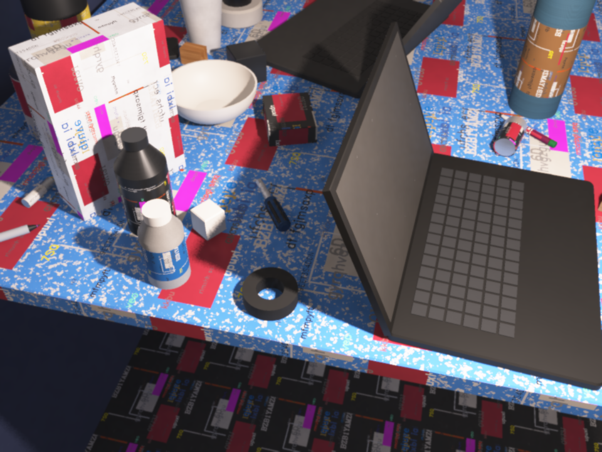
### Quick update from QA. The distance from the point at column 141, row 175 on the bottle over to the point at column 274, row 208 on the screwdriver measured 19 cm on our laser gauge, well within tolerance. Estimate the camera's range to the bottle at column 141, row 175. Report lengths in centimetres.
78.3 cm from the camera.

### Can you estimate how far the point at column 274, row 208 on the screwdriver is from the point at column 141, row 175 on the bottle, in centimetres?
Using the given value, 19 cm.

